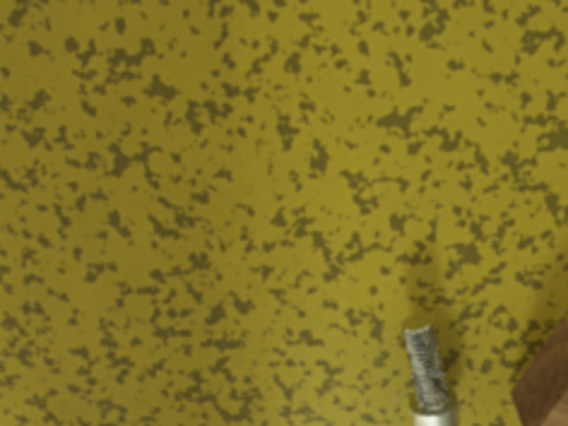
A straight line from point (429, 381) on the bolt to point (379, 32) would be 101 millimeters long.
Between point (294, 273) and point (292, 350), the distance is 27 millimeters.
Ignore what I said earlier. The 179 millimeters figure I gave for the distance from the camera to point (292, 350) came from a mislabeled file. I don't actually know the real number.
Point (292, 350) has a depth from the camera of 181 millimeters.
